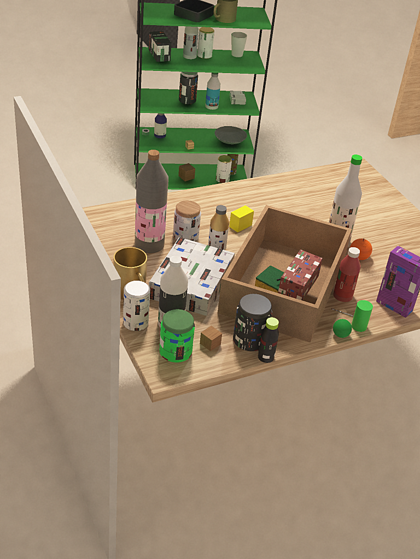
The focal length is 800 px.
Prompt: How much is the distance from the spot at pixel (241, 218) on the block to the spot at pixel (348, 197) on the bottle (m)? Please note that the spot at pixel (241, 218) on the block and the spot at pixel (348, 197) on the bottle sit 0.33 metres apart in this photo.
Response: I get 0.33 metres.

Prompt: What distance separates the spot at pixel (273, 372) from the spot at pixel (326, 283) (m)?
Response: I get 0.89 metres.

